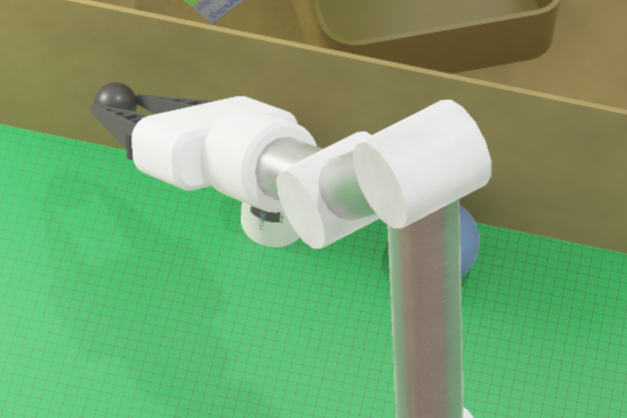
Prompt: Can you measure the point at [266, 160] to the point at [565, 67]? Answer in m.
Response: 0.48 m or so.

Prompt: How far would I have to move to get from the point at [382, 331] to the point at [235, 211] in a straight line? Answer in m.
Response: It comes to 0.16 m.

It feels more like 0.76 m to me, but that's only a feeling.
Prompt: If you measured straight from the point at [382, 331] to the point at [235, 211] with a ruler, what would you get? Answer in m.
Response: Just about 0.16 m.

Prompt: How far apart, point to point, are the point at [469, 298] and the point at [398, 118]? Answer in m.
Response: They're about 0.15 m apart.

